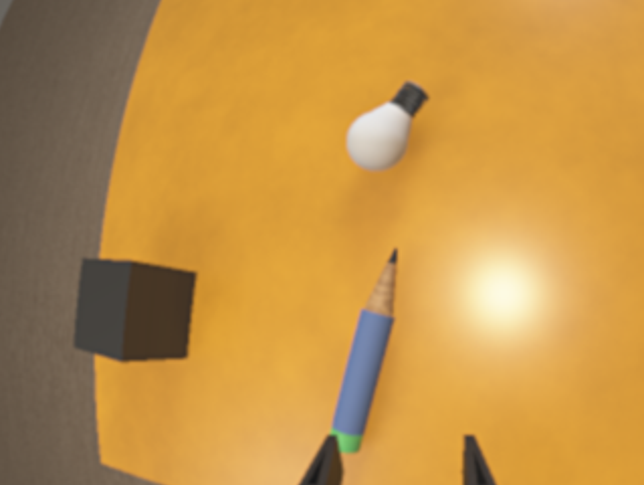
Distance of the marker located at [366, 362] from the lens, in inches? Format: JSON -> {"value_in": 8.3}
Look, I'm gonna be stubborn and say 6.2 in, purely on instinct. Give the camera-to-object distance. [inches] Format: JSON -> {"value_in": 8.3}
